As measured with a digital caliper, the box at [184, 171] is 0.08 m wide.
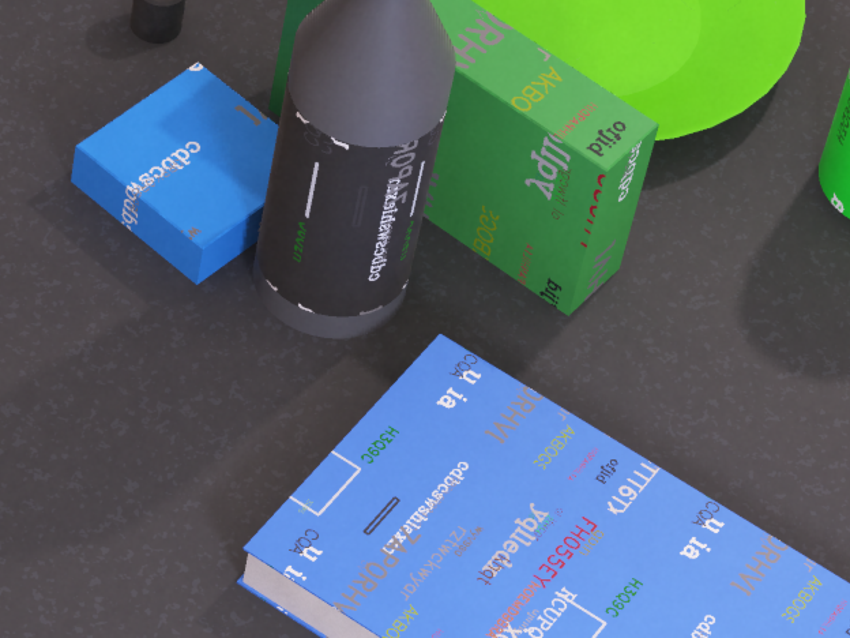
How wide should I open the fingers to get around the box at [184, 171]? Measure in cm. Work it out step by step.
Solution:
Physical span ≈ 8.0 cm, as given
No estimate is needed, so the answer is 8.0 cm.
